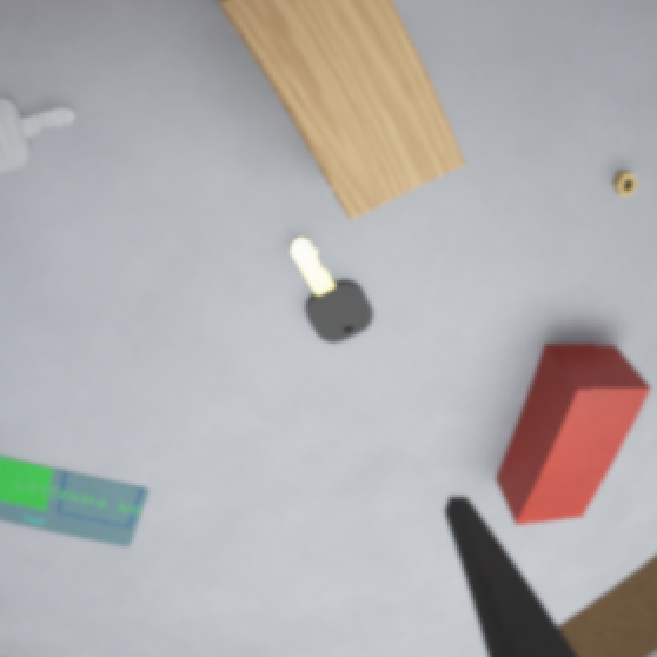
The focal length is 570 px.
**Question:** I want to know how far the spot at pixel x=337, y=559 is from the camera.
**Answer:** ~329 millimeters

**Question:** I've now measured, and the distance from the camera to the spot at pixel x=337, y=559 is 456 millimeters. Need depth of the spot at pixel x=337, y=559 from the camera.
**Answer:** 456 millimeters

